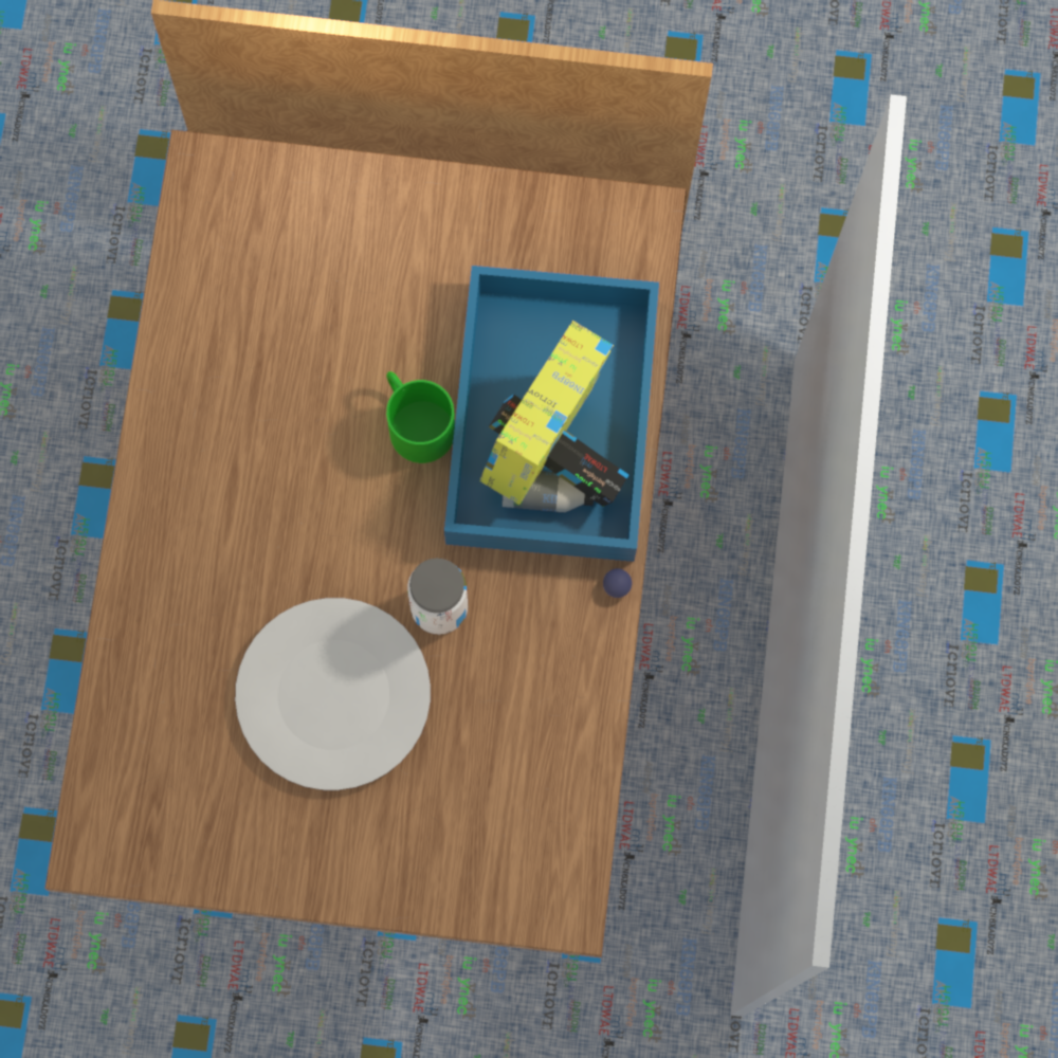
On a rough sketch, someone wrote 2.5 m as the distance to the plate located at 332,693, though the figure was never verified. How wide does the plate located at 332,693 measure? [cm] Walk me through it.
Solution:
Distance: about 332.0 cm
Endpoints: (236, 693), (429, 693)
Size in pixels = 429 - 236 = 193 px
Focal length: about 2470 px
Physical size = distance * size in pixels / focal length = 332.0 * 193 / 2470 = 25.9 cm
